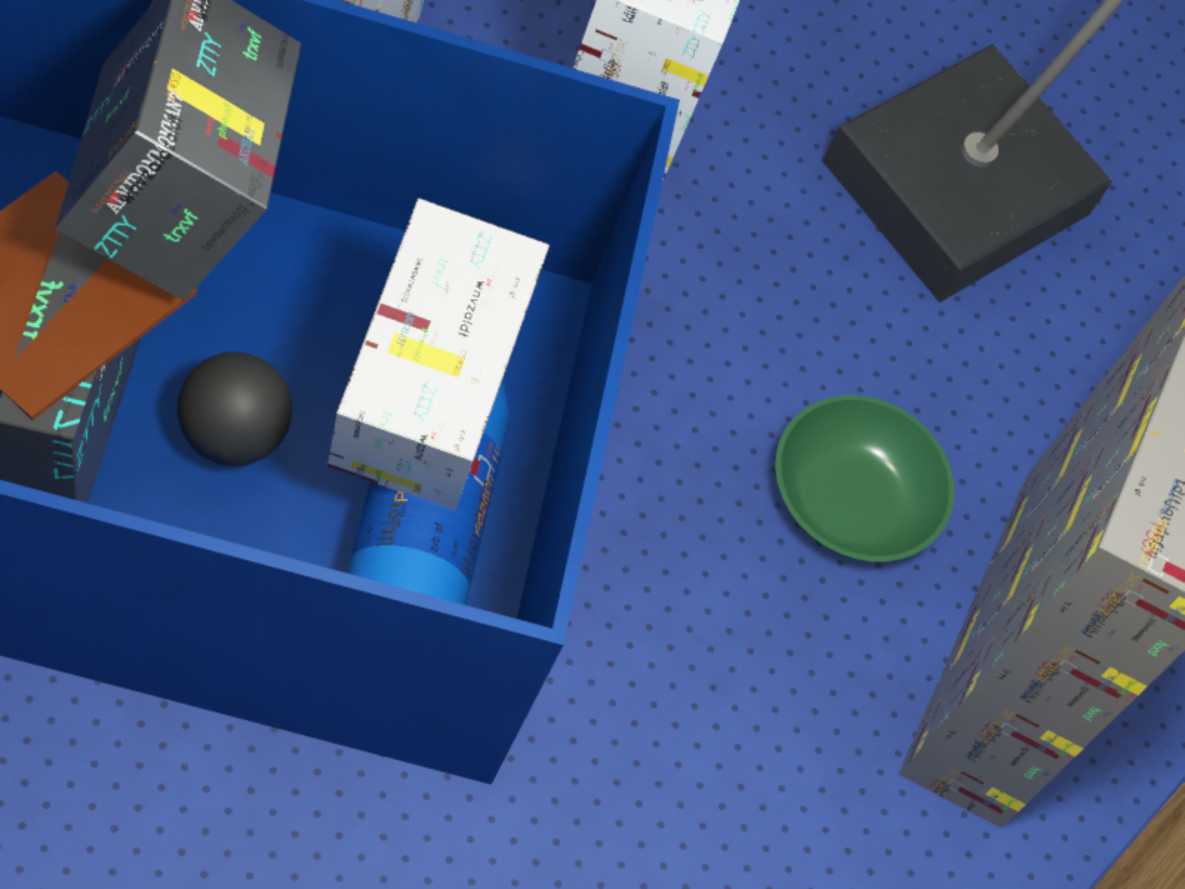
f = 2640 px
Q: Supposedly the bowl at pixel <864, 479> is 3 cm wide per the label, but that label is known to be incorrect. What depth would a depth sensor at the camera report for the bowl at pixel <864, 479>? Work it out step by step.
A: True span ≈ 9.5 cm
Edges: (776, 478), (951, 478)
Span in the image = 951 − 776 = 175 px
Depth = focal length × true span ÷ span in the image = 2640 × 9.5 ÷ 175 = 143.3 cm
